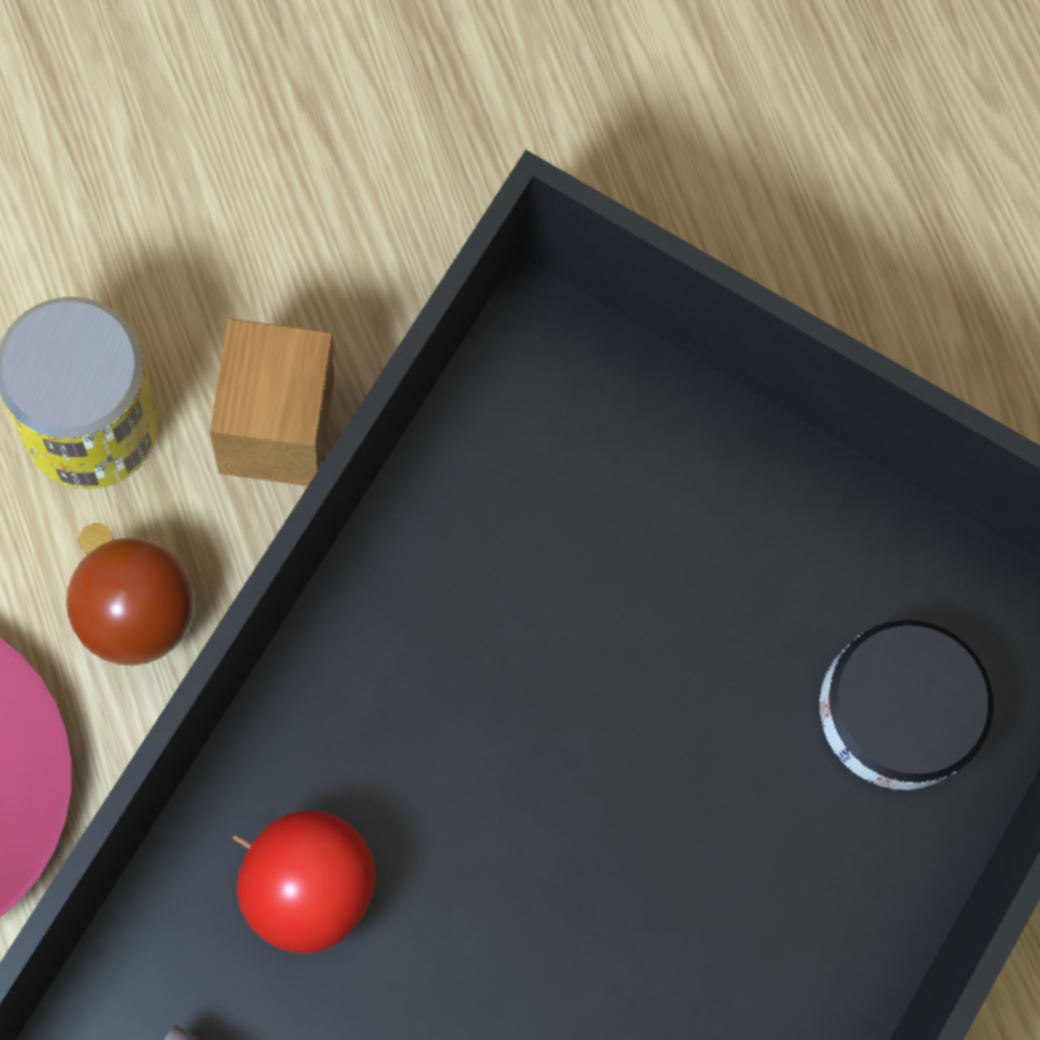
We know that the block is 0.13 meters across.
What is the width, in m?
0.13
